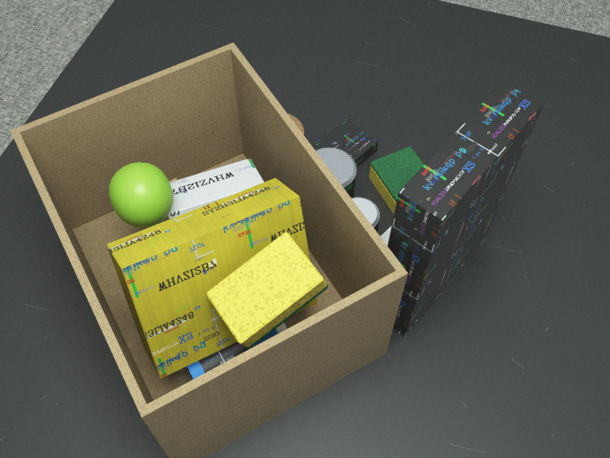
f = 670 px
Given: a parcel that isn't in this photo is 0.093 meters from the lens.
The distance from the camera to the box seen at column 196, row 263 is 0.746 meters.
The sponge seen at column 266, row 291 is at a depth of 0.736 meters.
